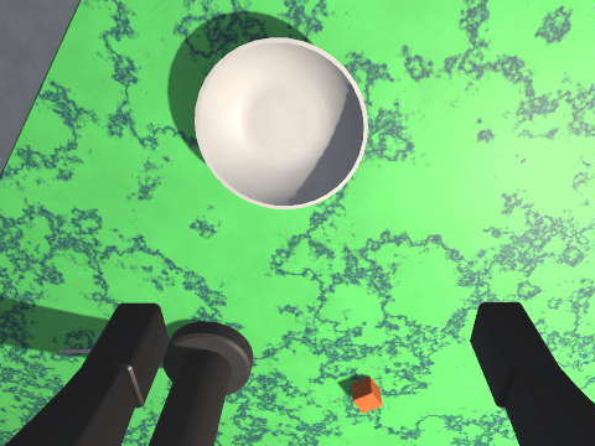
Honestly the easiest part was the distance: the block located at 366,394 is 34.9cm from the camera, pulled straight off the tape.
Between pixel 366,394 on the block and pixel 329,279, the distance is 11cm.
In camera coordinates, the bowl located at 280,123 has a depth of 26.2cm.
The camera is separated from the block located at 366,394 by 34.9cm.
